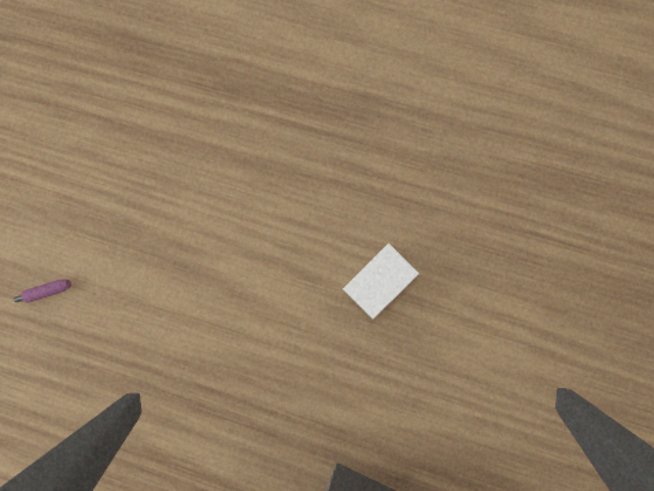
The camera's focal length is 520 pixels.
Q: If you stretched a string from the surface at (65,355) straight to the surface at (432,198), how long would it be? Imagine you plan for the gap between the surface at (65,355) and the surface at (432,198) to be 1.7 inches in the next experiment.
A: 13.9 inches
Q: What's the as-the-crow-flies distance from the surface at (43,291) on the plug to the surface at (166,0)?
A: 11 inches
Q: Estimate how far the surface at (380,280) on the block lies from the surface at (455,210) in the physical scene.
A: 3.4 inches
